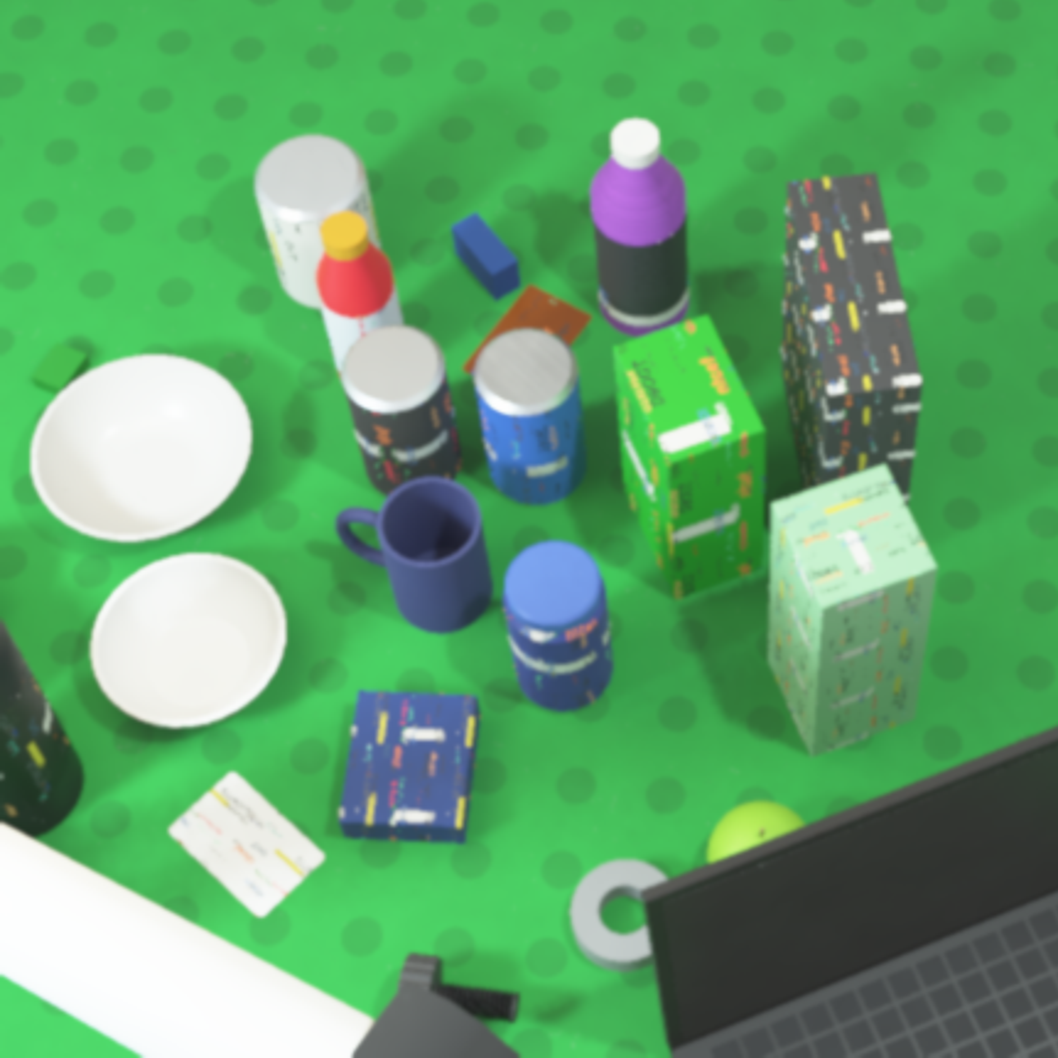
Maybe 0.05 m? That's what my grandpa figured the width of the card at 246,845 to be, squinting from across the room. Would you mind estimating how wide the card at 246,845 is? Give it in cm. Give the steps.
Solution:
Depth ≈ 148.9 cm
Endpoints: (215, 876), (276, 812)
Size in the image = √((276 − 215)² + (876 − 812)²) = 88 px
Focal length ≈ 2400 px
Real size = depth × size in the image ÷ focal length = 148.9 × 88 ÷ 2400 = 5.5 cm
